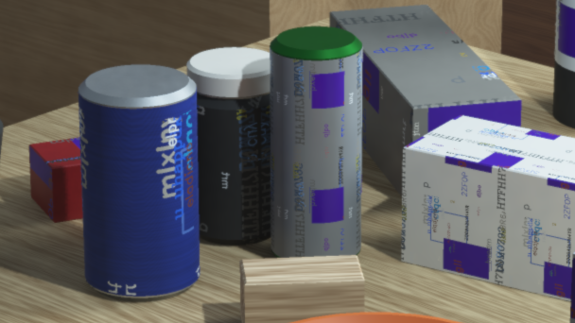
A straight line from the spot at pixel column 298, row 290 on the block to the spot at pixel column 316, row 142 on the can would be 0.11 m long.
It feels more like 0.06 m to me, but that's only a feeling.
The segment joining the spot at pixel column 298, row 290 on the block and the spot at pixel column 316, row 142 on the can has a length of 0.11 m.
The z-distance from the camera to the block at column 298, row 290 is 1.42 m.
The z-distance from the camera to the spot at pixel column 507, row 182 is 1.47 m.
